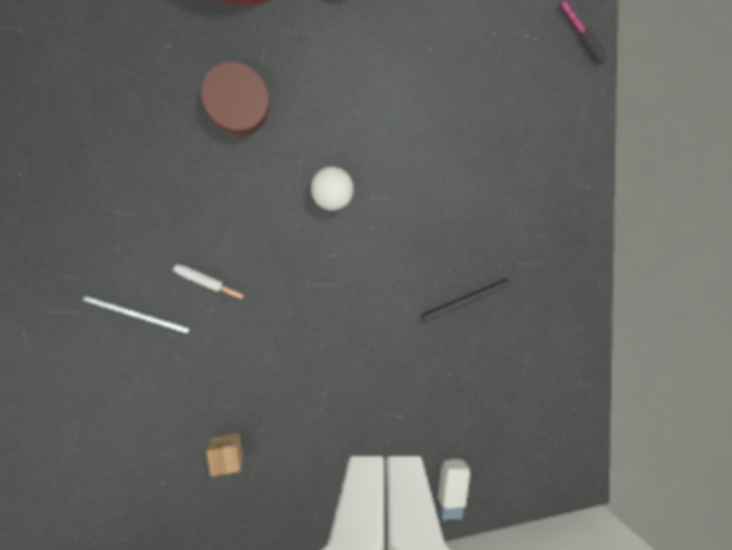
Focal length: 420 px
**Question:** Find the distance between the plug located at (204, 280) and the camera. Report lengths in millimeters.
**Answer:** 321 mm

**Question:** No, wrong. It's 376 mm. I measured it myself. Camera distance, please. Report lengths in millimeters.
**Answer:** 376 mm

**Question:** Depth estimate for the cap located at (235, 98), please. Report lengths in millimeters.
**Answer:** 355 mm

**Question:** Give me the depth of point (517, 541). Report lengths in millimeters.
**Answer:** 475 mm

